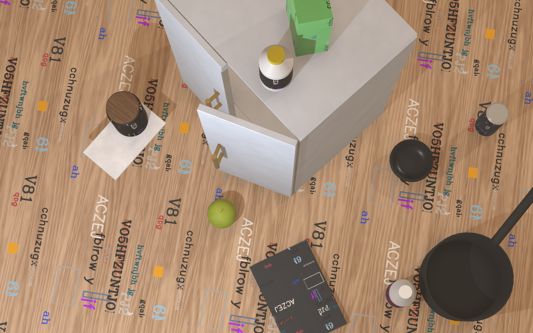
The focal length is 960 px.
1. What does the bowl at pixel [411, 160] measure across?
0.11 m.
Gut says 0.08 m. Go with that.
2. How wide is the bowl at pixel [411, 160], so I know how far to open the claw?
0.11 m.
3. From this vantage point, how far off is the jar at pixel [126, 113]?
2.14 m.
